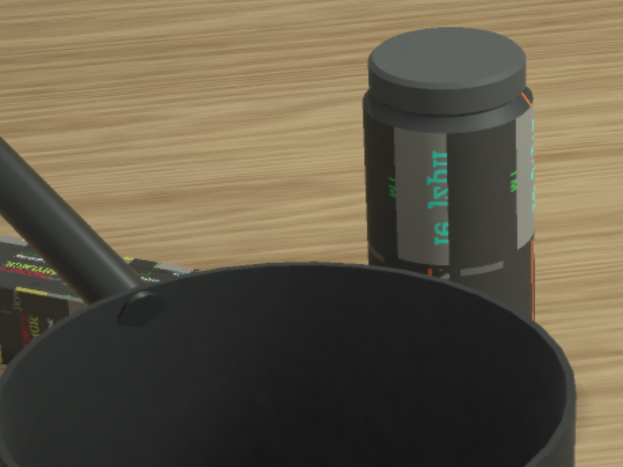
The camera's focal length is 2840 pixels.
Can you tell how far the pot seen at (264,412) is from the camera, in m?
around 1.078 meters
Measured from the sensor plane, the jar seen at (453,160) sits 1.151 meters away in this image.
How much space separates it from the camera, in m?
1.151 meters
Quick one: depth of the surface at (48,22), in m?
around 1.607 meters
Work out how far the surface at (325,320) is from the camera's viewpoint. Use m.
around 1.061 meters
